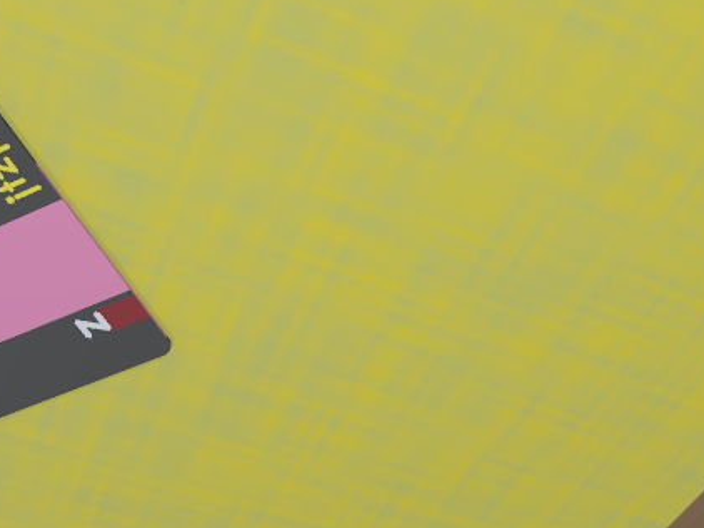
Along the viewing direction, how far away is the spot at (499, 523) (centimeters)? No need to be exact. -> About 25cm.
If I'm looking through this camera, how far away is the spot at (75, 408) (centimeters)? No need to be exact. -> About 22cm.
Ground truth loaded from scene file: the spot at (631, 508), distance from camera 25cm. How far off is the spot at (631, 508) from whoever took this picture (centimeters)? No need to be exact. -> 25cm.
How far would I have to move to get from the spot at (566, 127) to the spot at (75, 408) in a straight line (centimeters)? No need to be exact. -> About 13cm.
